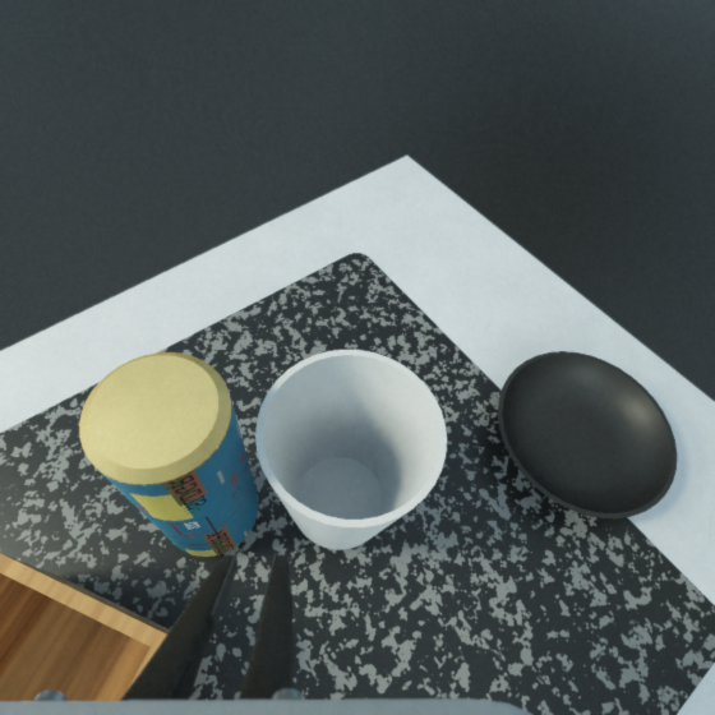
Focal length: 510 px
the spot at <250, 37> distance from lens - 218.3 cm
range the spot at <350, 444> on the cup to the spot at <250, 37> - 240.6 cm
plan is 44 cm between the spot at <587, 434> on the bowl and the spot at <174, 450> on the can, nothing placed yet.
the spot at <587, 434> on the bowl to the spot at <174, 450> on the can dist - 27.2 cm
